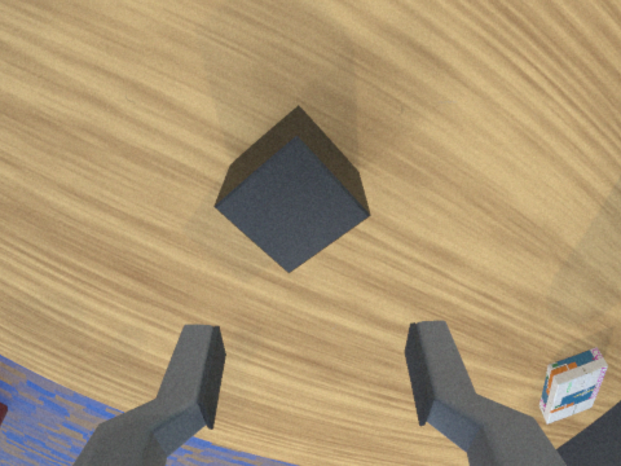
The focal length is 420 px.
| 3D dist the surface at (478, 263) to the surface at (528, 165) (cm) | 6.5 |
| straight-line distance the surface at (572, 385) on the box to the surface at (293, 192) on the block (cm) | 27.9 |
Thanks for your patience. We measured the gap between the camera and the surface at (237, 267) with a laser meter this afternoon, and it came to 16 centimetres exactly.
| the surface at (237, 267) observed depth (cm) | 16 |
